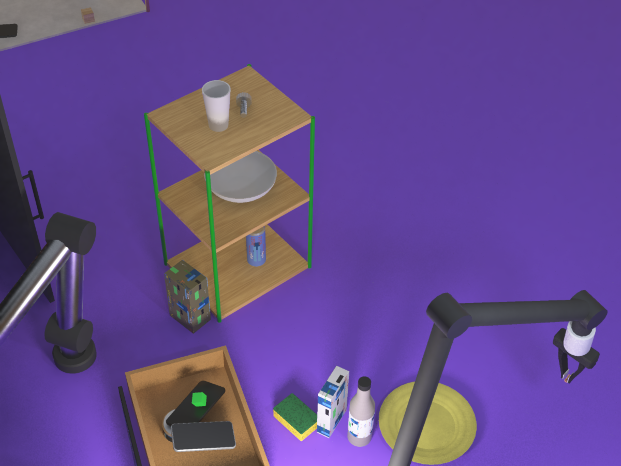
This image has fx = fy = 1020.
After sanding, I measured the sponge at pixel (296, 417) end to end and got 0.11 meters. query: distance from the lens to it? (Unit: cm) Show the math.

Physical size ≈ 11.0 cm (your figure)
Endpoints: (280, 402), (312, 431)
Apparent size = √((312 − 280)² + (431 − 402)²) = 43 px
Depth = focal length × physical size / apparent size = 1020 × 11.0 / 43 = 260.9 cm
